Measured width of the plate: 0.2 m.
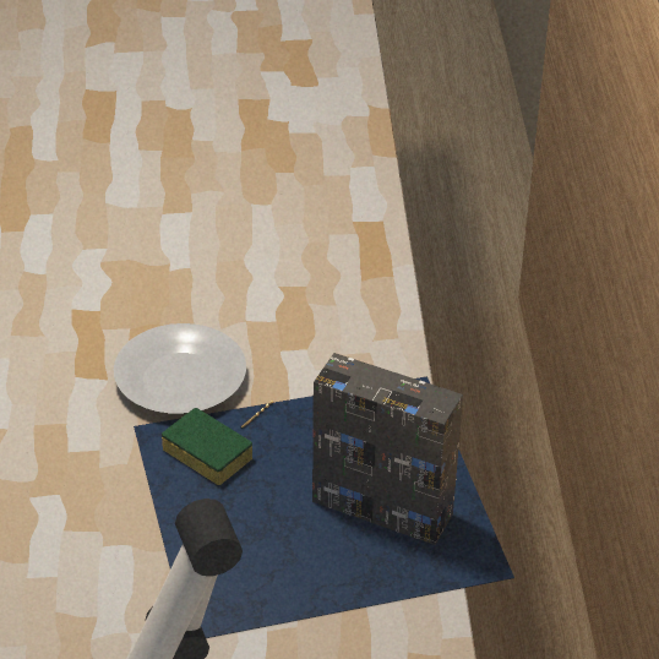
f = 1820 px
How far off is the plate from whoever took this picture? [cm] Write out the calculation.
True size ≈ 20.0 cm (given)
Endpoints: (114, 368), (245, 368)
Apparent size = 245 - 114 = 131 px
Distance from the camera = focal length × true size / apparent size = 1820 × 20.0 / 131 = 277.9 cm
